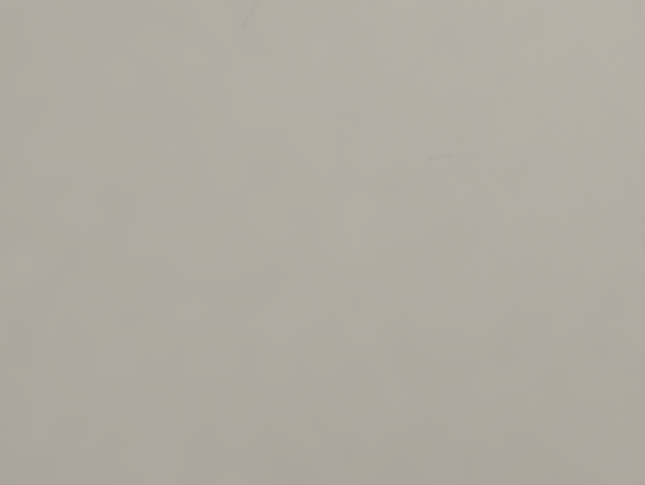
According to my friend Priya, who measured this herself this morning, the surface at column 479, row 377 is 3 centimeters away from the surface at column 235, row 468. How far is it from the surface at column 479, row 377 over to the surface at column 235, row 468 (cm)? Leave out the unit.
3
